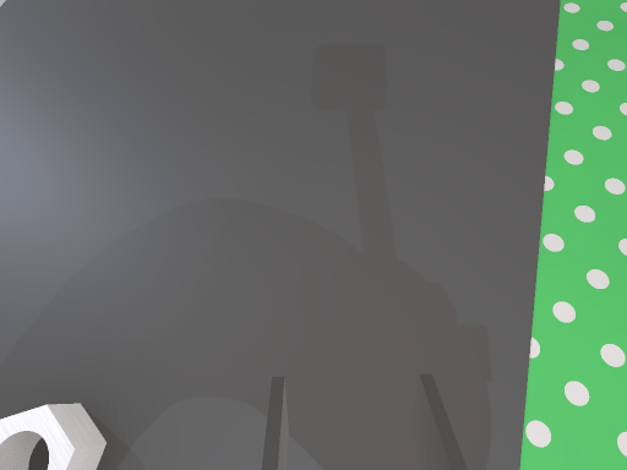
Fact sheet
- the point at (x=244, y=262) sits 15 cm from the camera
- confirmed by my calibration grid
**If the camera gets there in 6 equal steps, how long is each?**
2.5 cm

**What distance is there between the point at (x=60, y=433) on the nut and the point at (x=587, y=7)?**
29.7 cm

